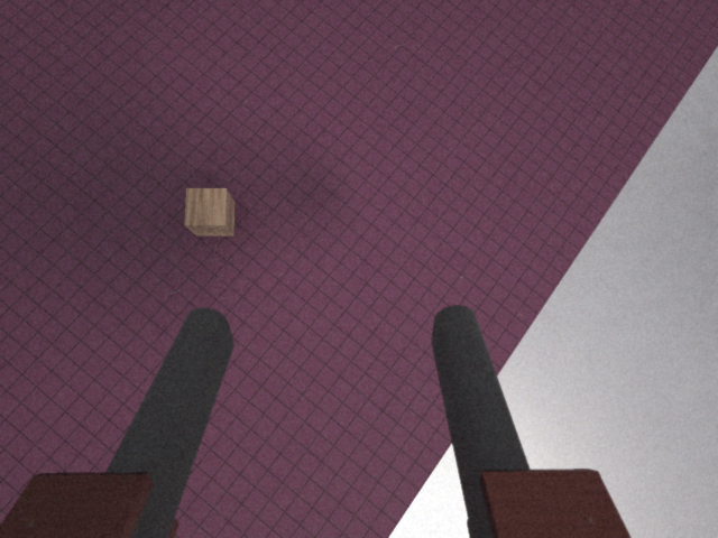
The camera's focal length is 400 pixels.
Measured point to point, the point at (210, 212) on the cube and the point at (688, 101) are 1499 mm apart.
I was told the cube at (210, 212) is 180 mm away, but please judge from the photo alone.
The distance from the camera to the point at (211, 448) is 193 mm.
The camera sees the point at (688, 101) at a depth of 1166 mm.
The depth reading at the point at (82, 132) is 217 mm.
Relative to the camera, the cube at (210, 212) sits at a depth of 195 mm.
